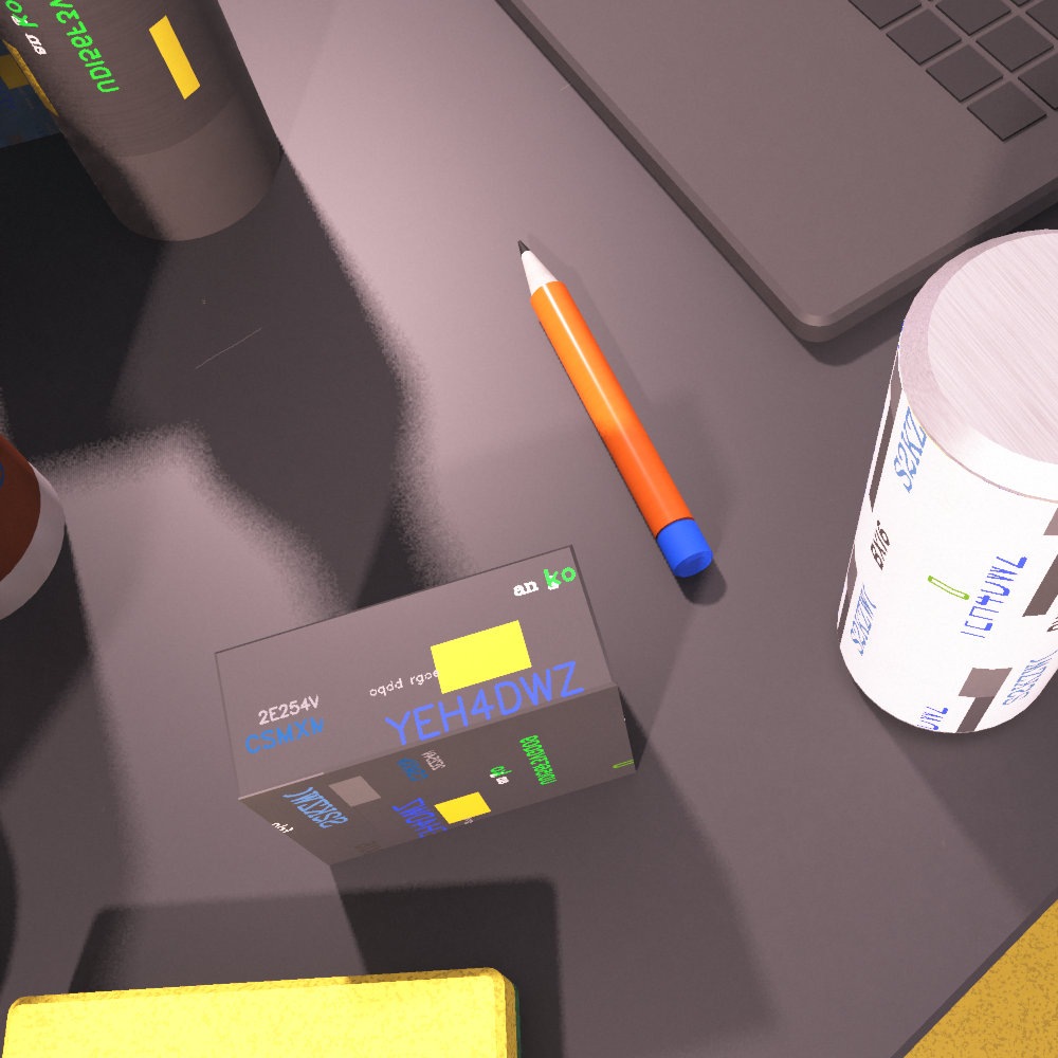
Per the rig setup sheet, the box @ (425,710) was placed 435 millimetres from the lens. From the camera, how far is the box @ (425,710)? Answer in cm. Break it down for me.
Depth ≈ 43.5 cm (your figure)
So the depth is 43.5 cm.
